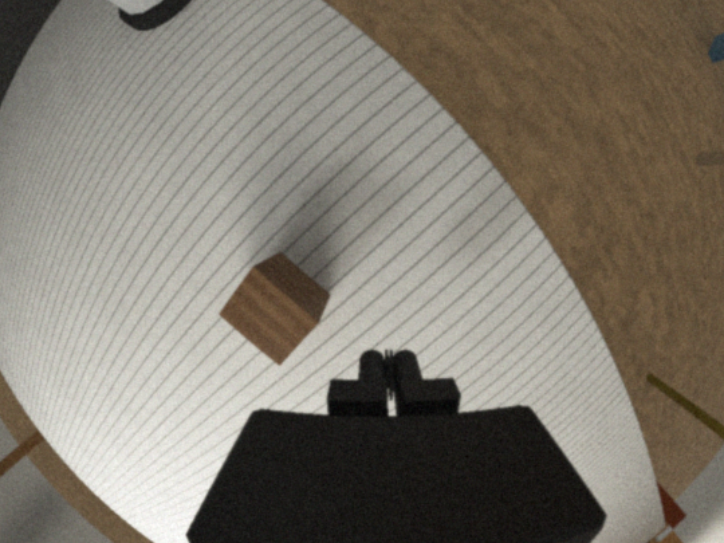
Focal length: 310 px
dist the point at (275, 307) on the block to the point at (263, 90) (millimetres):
146
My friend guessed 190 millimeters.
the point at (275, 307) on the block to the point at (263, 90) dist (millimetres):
146
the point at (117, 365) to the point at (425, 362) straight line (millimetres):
292
